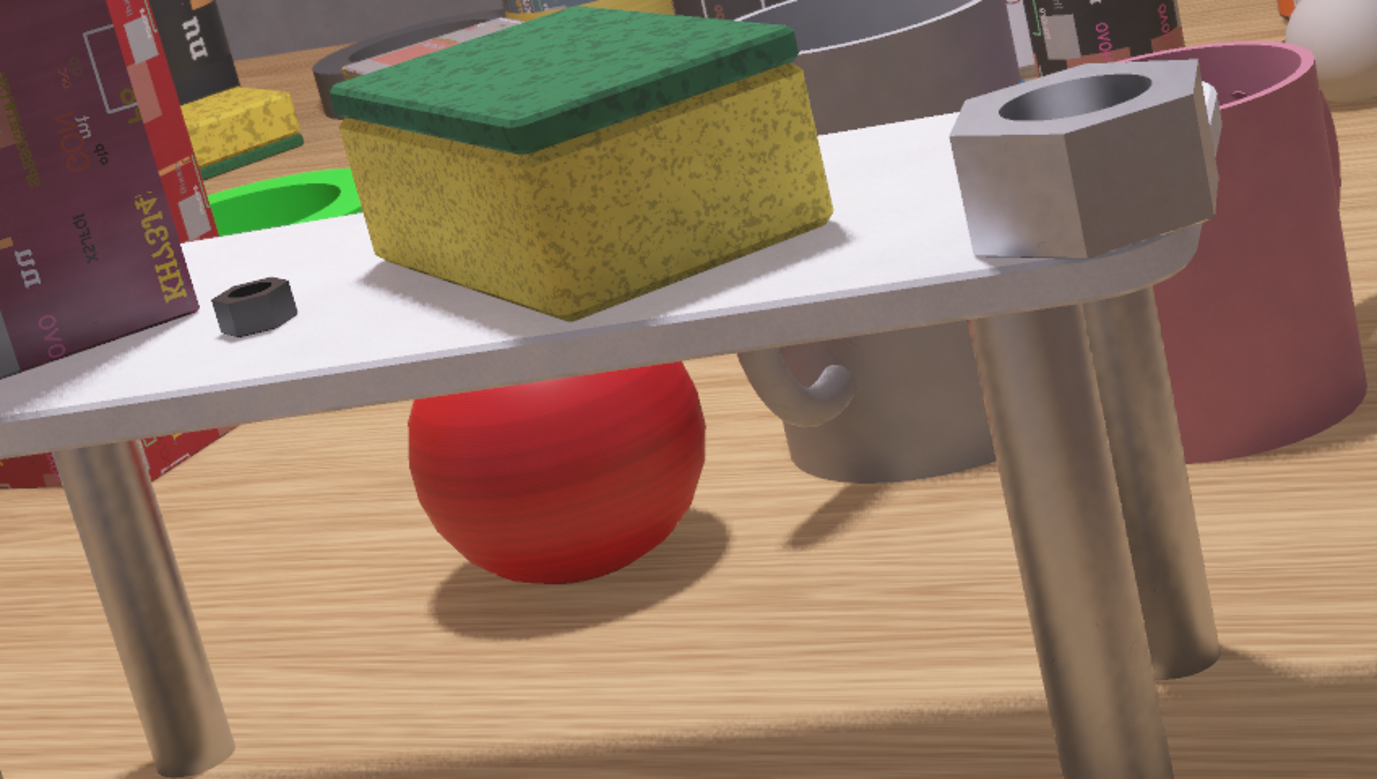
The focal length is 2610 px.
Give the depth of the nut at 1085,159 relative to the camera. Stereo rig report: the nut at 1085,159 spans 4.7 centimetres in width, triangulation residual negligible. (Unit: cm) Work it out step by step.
Real size ~ 4.7 cm (given)
Edge pixels: (961, 187), (1210, 135)
Apparent size = sqrt((1210 - 961)**2 + (187 - 135)**2) = 254 px
Depth = focal length * real size / apparent size = 2610 * 4.7 / 254 = 48.3 cm
